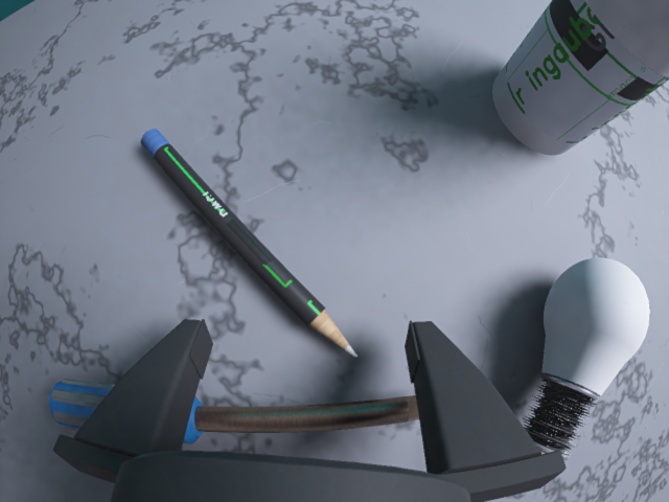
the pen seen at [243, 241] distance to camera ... 118 mm
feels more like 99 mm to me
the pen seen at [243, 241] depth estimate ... 118 mm
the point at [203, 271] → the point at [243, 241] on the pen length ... 22 mm
